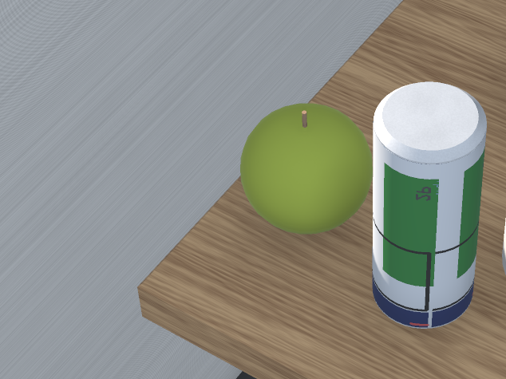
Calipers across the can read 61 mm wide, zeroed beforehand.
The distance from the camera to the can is 873 mm.
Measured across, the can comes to 61 mm.
